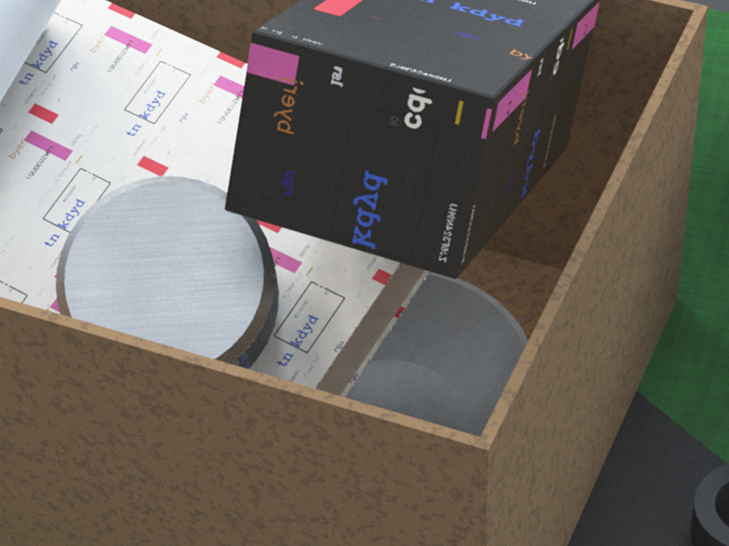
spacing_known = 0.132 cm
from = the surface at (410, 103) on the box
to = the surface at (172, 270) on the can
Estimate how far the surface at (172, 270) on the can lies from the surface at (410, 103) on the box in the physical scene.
I think there's been a mix-up: it looks like 0.132 metres, not 0.132 cm.

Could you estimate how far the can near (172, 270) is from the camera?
0.88 metres

